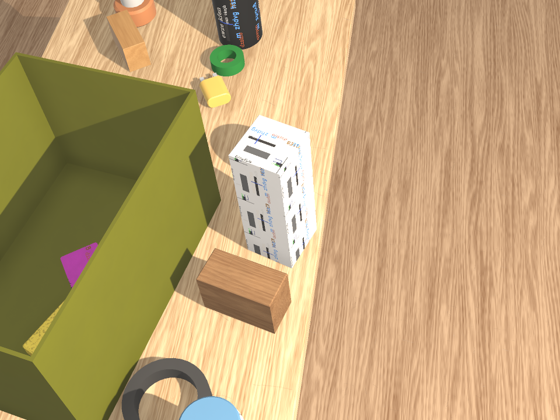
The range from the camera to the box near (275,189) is 0.908 metres.
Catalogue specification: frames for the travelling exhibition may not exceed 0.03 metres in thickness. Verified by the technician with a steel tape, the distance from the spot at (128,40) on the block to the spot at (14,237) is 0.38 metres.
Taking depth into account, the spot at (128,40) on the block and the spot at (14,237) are 0.38 metres apart.
